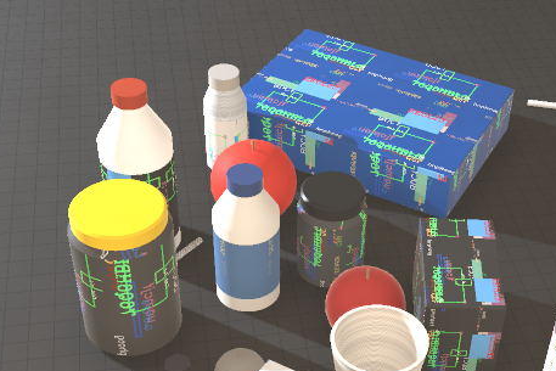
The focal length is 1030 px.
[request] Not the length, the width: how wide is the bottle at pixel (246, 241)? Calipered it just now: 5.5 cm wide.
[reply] 5.5 cm.
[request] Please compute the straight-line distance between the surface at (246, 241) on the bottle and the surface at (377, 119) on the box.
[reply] 26 cm.
